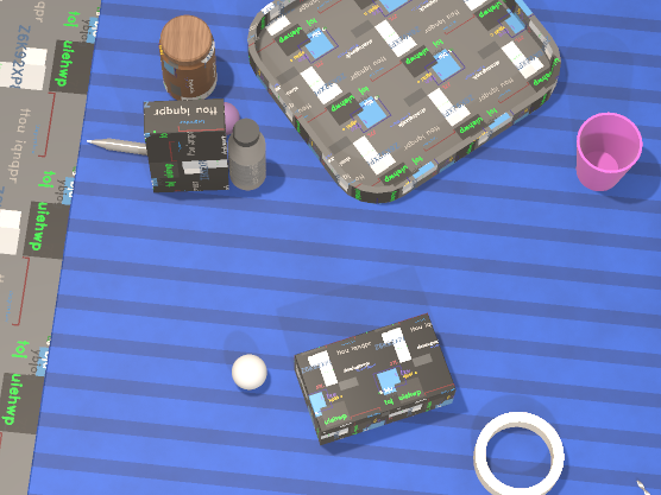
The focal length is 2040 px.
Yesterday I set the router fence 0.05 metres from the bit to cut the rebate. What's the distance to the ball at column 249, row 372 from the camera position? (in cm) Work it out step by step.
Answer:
Real span ≈ 3.7 cm
Edges: (232, 372), (265, 372)
Span in the image = 265 − 232 = 33 px
Depth = focal length × real span / span in the image = 2040 × 3.7 / 33 = 228.7 cm
